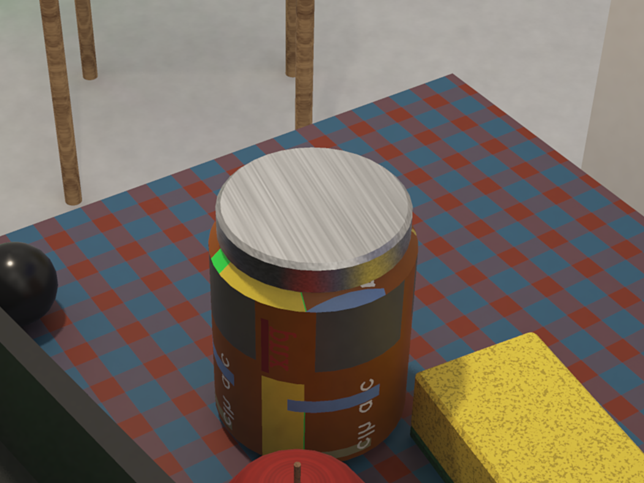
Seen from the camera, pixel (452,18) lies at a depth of 270.9 centimetres.
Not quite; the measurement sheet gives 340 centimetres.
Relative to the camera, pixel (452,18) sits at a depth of 340 centimetres.
